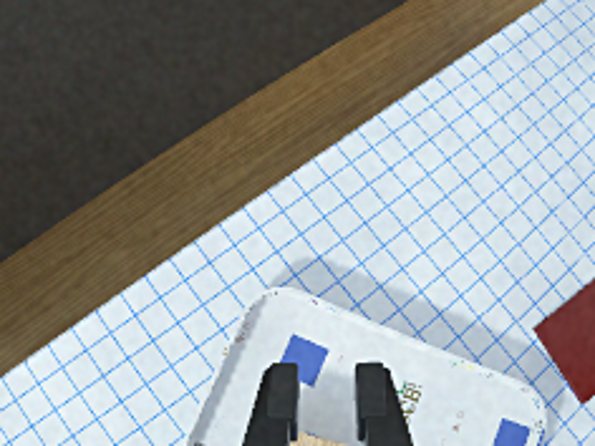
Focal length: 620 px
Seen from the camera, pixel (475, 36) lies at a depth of 1232 millimeters.
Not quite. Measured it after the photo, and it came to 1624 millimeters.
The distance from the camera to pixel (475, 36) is 1624 millimeters.
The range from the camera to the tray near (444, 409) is 398 millimeters.
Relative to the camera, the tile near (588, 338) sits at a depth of 416 millimeters.
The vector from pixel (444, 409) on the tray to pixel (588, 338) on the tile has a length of 123 millimeters.
